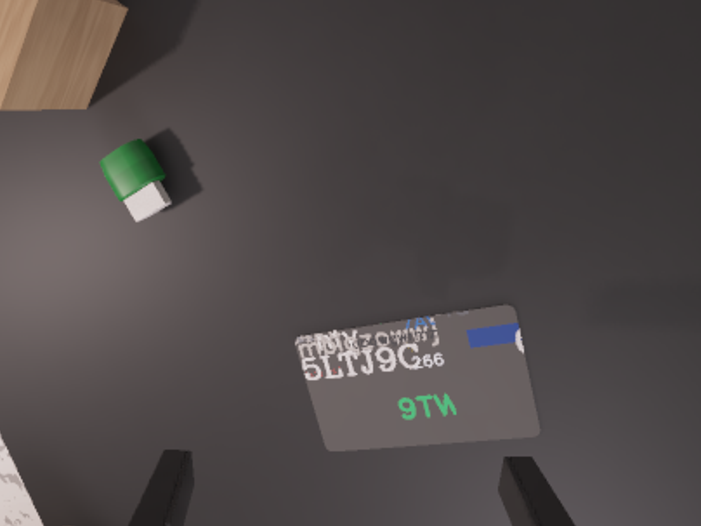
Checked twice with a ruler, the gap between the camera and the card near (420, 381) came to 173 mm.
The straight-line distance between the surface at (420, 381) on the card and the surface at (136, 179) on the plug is 112 mm.
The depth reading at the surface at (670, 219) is 147 mm.
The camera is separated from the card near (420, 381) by 173 mm.
